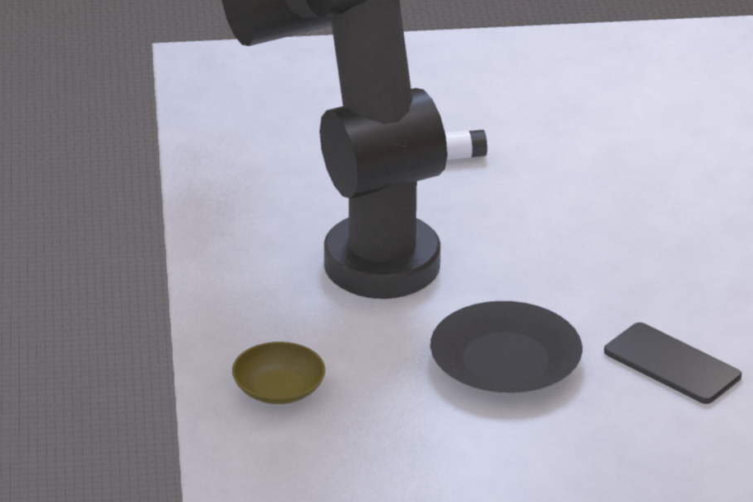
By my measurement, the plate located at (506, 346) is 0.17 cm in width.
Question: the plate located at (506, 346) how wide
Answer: That 0.17 cm doesn't fit this picture. I'd estimate 0.17 m.

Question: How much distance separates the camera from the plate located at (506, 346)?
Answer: 3.58 m

